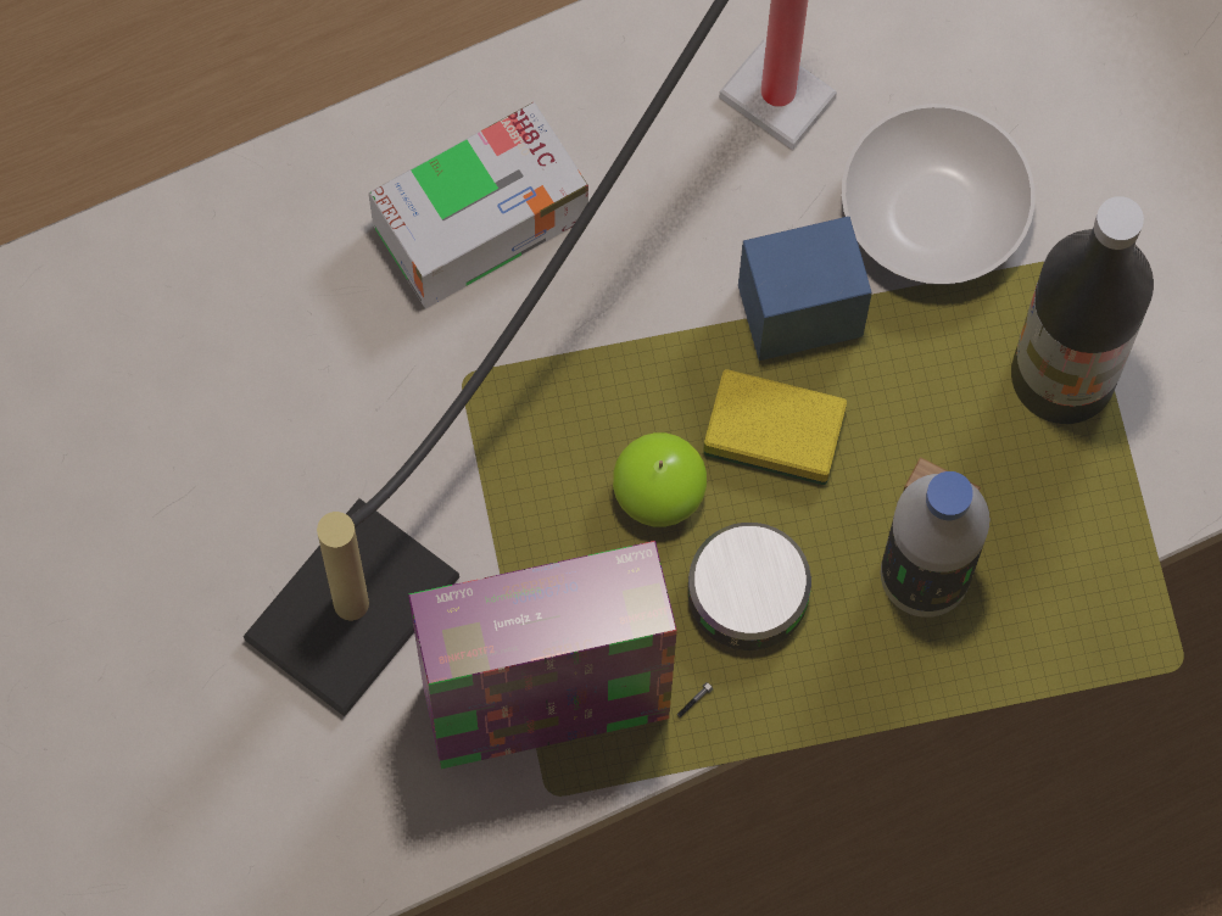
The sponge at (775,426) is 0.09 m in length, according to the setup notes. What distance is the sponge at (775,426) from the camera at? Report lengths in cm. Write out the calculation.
Actual size = 9.0 cm, as given
Opposite edges: (713, 411), (836, 442)
Apparent size = √((836 - 713)² + (442 - 411)²) = 127 px
Focal length ≈ 3800 px
Depth = focal length × actual size / apparent size = 3800 × 9.0 / 127 = 269.3 cm
